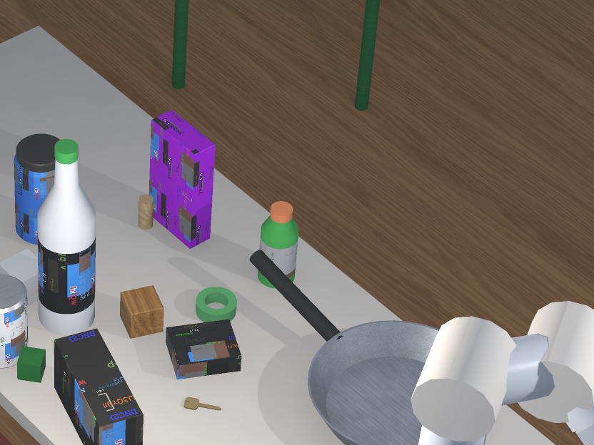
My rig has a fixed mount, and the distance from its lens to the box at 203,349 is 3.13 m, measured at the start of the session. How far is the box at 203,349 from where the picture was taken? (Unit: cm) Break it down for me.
Depth = 313.0 cm (as stated)
There's nothing to calculate: the depth is 313.0 cm.
